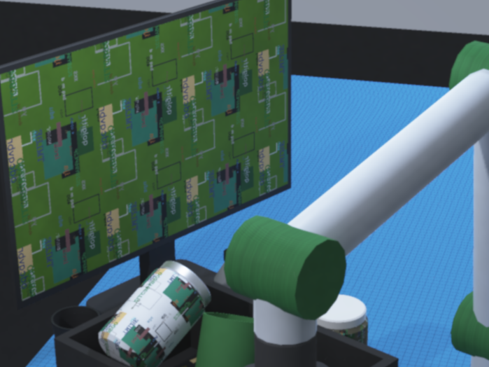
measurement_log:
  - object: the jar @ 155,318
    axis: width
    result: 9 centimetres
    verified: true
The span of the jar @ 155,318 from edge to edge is 9 centimetres.
